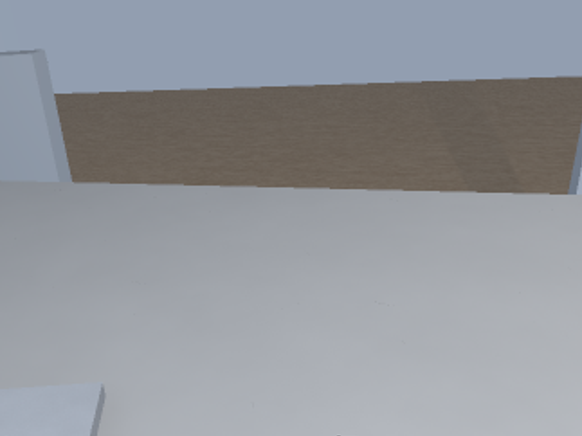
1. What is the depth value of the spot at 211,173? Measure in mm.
It's roughly 2889 mm from the lens.
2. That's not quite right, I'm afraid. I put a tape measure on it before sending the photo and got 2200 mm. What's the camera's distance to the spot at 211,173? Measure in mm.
That's given as 2200 mm.
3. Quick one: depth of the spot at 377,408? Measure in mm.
It's 222 mm away.
